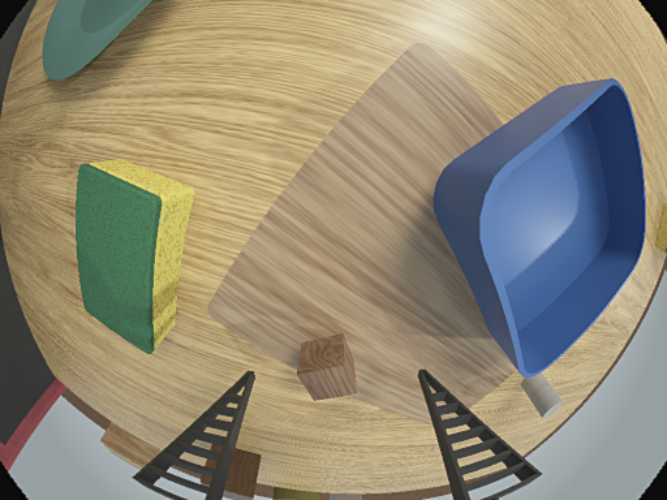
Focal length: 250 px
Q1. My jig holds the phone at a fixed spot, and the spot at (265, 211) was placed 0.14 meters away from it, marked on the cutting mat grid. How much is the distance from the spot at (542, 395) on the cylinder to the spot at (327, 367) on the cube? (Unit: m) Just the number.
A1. 0.26

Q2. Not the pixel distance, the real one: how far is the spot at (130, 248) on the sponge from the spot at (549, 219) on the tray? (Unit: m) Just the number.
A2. 0.281

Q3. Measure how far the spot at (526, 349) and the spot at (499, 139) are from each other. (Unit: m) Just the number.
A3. 0.171

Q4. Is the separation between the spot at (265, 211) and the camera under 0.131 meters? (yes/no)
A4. No

